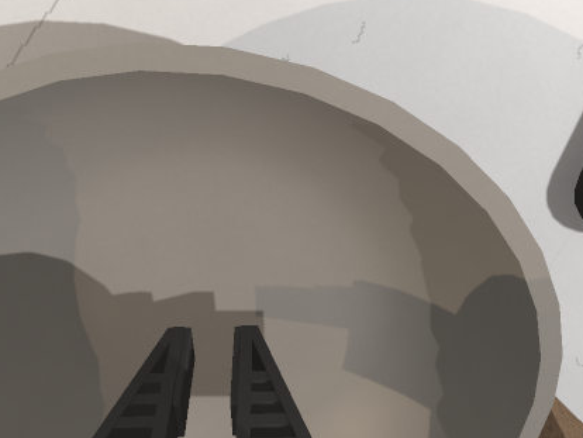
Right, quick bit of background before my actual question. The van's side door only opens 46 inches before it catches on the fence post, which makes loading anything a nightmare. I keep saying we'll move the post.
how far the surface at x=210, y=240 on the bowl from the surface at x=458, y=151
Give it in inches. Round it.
2
